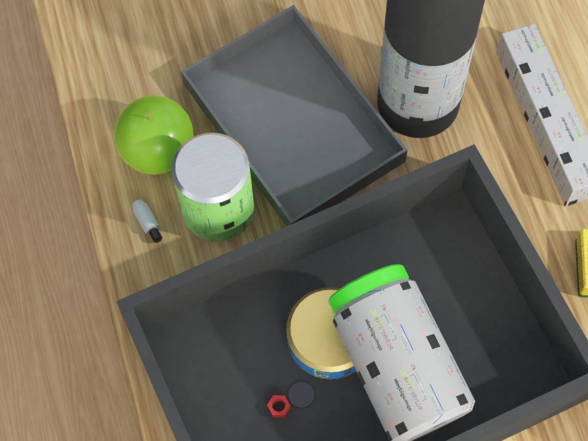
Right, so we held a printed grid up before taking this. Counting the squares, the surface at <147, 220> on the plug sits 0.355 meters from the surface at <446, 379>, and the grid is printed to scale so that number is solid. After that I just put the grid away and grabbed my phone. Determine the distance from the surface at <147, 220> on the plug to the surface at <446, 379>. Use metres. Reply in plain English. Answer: 0.355 meters
